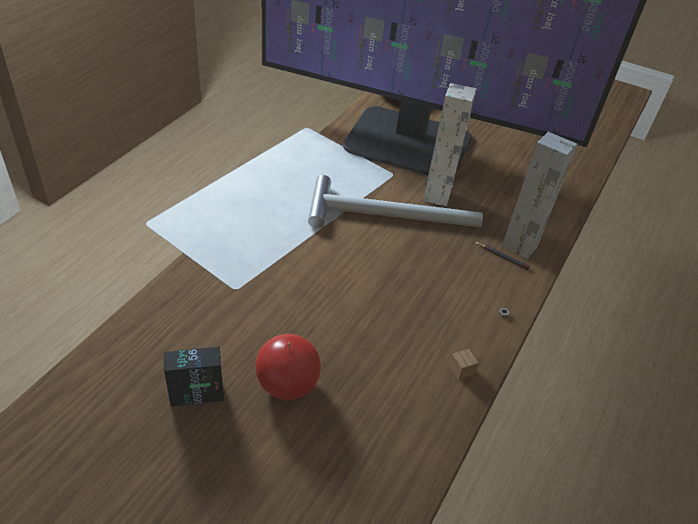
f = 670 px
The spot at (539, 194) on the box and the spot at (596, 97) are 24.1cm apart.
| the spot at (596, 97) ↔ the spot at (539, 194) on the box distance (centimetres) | 24.1 |
